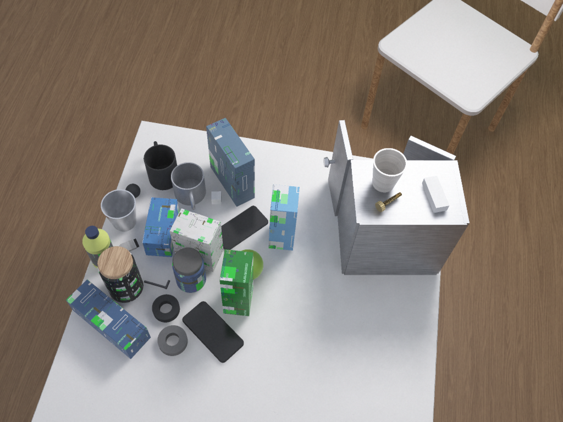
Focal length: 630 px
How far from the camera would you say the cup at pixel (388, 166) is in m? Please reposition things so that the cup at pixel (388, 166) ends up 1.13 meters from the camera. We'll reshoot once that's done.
~1.42 meters.
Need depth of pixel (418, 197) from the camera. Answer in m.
~1.42 meters.
